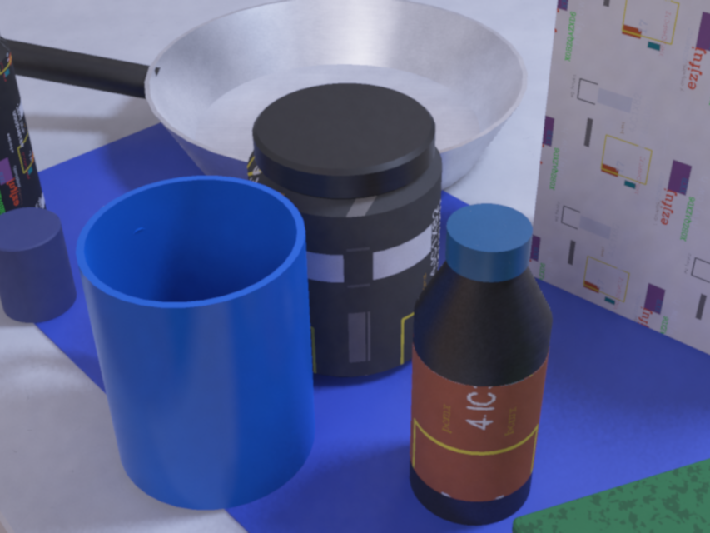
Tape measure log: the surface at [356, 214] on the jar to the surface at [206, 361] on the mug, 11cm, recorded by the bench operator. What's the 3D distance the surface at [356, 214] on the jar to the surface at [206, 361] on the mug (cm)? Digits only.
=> 11
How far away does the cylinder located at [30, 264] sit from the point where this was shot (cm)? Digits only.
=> 59.3
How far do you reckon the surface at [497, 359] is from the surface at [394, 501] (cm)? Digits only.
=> 11.5
